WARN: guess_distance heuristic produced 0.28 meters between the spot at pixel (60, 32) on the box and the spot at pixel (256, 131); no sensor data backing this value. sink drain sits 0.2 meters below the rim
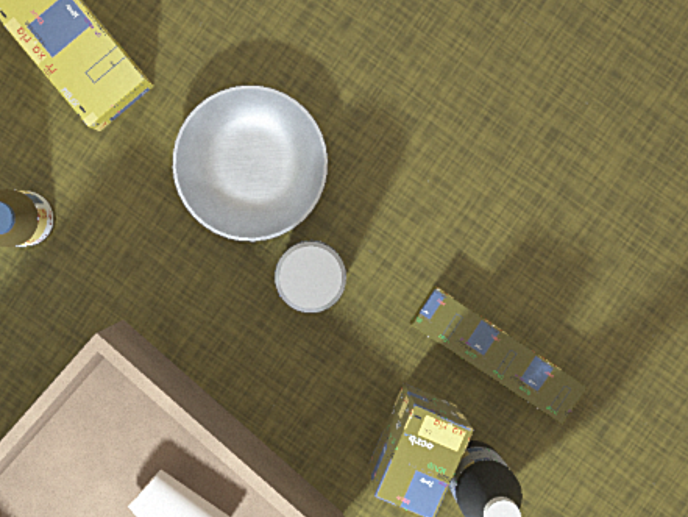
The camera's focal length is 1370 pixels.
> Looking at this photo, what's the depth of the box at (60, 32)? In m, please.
Approx. 1.32 meters.
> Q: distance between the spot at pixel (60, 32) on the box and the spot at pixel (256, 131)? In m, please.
Approx. 0.22 meters.
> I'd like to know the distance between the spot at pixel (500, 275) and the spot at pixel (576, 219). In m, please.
Approx. 0.1 meters.
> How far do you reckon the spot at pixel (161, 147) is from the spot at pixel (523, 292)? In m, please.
Approx. 0.4 meters.
